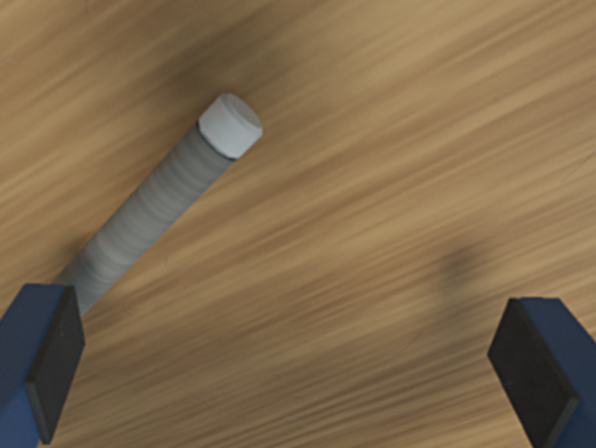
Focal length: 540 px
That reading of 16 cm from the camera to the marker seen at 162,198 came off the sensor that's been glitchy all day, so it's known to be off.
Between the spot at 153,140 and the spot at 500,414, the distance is 14 cm.
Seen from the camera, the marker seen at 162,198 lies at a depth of 11 cm.
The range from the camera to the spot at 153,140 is 12 cm.
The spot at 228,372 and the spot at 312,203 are 6 cm apart.
